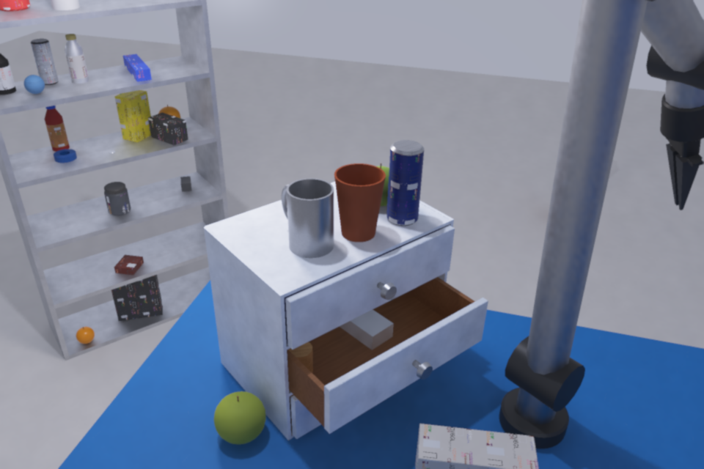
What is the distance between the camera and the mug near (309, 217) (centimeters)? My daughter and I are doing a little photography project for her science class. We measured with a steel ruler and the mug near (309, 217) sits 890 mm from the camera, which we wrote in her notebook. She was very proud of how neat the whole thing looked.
89 centimeters

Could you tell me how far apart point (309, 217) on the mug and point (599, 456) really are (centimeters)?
60.5 centimeters

